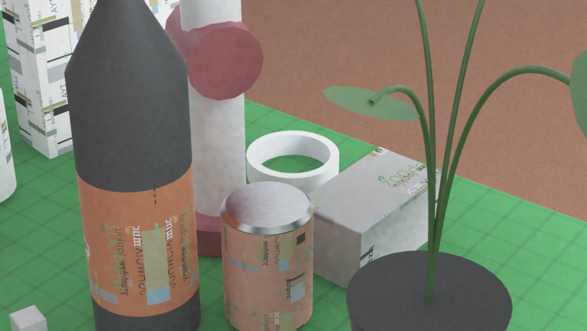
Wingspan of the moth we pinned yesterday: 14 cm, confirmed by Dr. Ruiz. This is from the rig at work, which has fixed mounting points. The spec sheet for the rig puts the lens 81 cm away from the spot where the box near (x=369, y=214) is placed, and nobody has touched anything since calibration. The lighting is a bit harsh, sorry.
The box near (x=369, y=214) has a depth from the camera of 81 cm.
